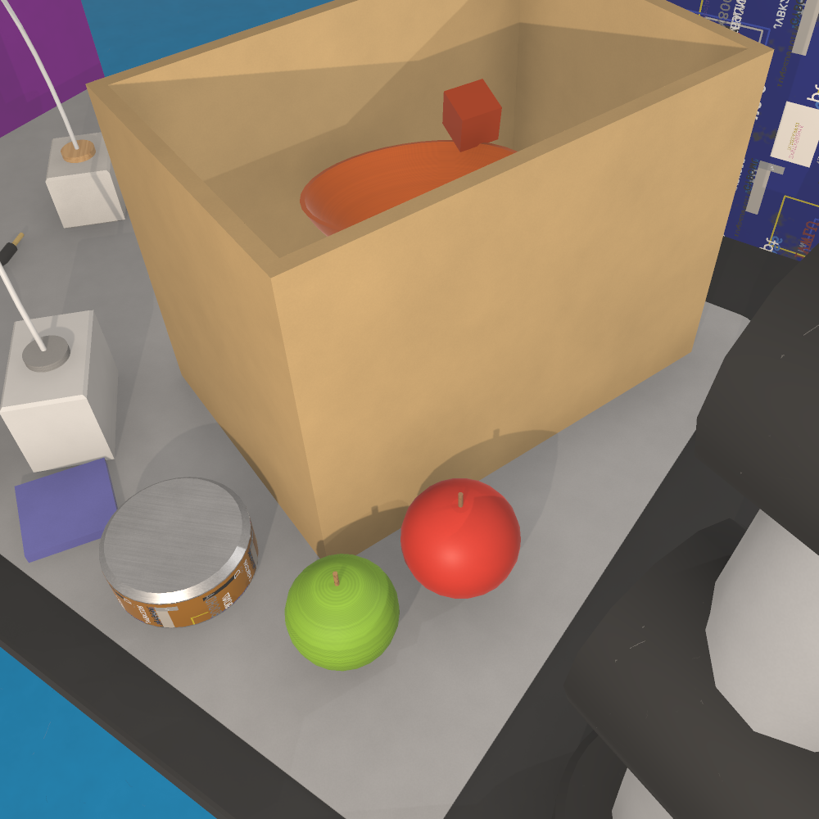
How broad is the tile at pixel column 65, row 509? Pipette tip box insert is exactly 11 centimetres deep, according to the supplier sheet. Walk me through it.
Depth ~ 54.7 cm
Edges: (20, 525), (114, 494)
Span in the image = sqrt((114 - 20)**2 + (525 - 494)**2) = 99 px
Focal length ~ 890 px
True span = depth * span in the image / focal length = 54.7 * 99 / 890 = 6.1 cm
